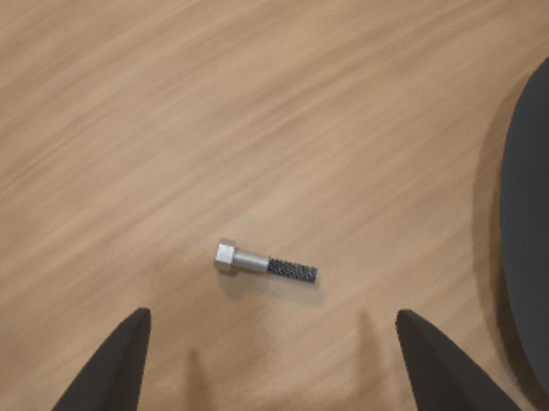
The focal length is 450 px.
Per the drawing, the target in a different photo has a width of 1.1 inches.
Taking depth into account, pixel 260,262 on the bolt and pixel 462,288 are 3.1 inches apart.
